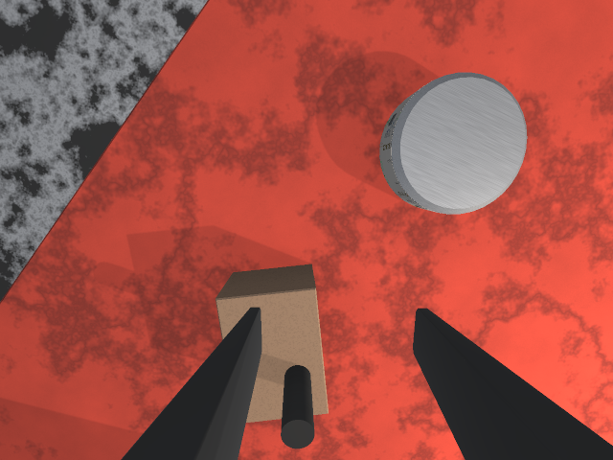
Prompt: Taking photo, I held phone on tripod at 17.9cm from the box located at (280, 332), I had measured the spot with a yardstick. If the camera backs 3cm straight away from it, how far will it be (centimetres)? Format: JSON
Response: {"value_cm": 20.9}

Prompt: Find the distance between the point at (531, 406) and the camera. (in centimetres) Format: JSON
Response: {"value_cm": 5.4}

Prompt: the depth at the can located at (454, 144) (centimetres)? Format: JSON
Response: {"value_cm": 17.7}

